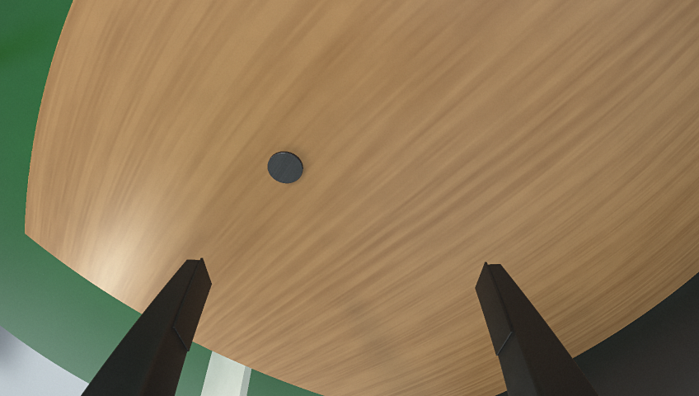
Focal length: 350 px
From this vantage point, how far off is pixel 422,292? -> about 24.7 centimetres
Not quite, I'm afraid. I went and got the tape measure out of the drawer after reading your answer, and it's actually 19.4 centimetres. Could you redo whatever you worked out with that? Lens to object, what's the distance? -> 19.4 centimetres
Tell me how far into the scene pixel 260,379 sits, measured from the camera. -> about 169 centimetres
